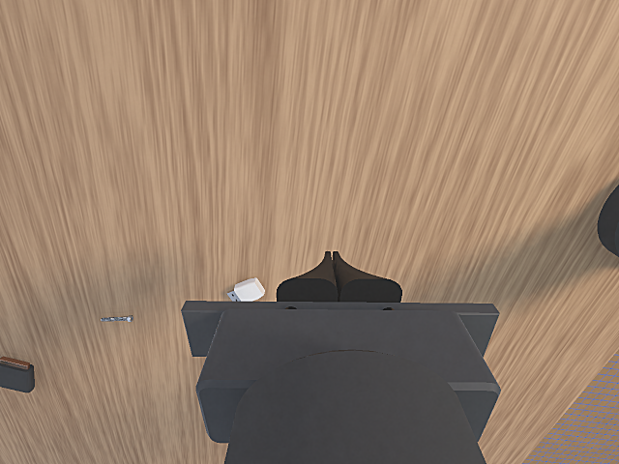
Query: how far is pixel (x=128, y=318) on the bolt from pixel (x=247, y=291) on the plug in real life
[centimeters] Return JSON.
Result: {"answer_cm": 12.4}
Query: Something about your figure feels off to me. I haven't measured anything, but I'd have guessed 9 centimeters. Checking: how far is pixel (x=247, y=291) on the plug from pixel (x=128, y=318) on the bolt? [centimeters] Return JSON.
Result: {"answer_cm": 12.4}
